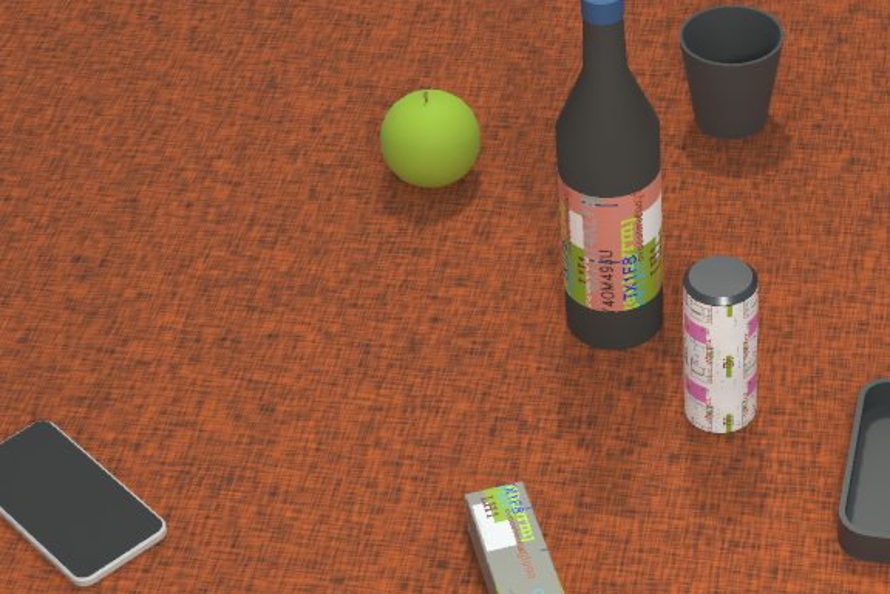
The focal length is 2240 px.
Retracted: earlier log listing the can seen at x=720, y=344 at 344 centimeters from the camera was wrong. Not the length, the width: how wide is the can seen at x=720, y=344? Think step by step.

Distance ~ 159.3 cm
Opposite edges: (683, 344), (756, 344)
Span in pixels = 756 - 683 = 73 px
Physical span = distance * span in pixels / focal length = 159.3 * 73 / 2240 = 5.2 cm
